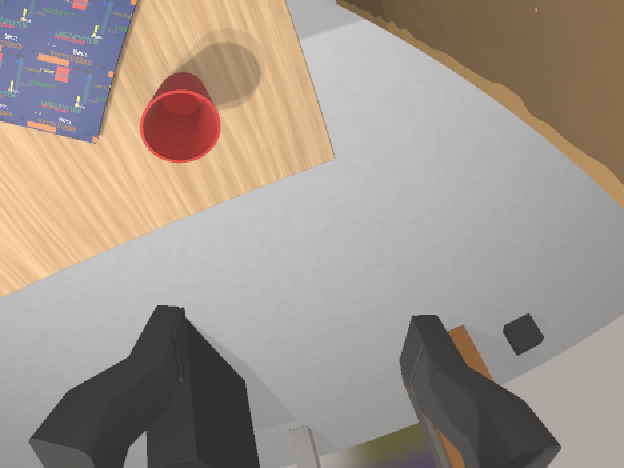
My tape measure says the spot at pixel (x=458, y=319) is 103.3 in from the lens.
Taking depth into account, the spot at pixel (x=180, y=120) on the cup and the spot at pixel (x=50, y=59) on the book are 6.5 in apart.
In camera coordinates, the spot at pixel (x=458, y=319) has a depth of 103.3 in.
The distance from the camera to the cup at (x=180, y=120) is 16.7 in.
